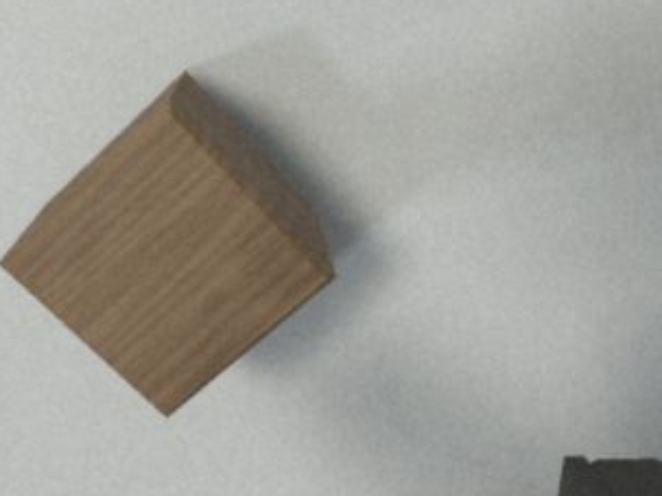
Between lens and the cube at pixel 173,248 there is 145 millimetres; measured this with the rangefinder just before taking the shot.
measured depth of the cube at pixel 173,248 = 145 millimetres
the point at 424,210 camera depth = 191 millimetres
